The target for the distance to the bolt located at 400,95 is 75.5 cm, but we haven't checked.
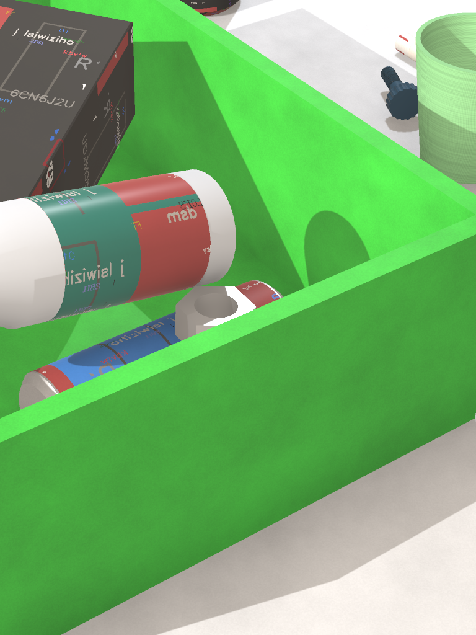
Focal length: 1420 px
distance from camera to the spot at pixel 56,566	56.8 cm.
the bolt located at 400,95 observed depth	92.7 cm.
